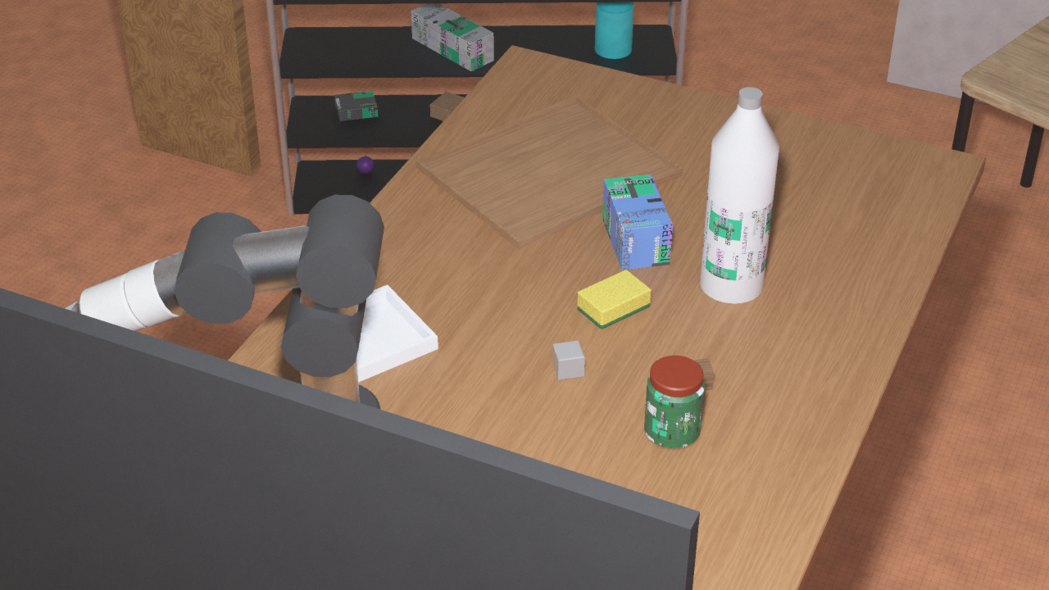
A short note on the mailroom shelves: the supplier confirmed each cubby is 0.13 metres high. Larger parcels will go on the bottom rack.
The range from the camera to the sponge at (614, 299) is 2.33 metres.
